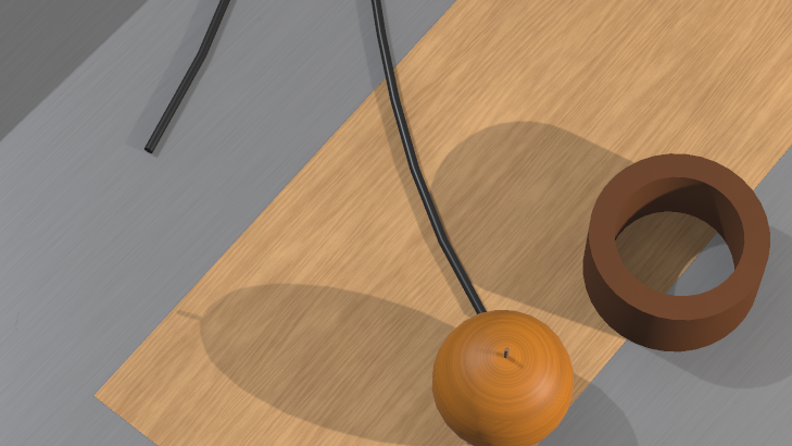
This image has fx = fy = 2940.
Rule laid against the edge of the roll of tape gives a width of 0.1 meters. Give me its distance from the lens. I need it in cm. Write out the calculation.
Physical size ≈ 10.0 cm (from the question)
Opposite edges: (587, 236), (764, 268)
Size in the image = sqrt((764 - 587)^2 + (268 - 236)^2) = 180 px
Distance = focal length * physical size / size in the image = 2940 * 10.0 / 180 = 163.3 cm
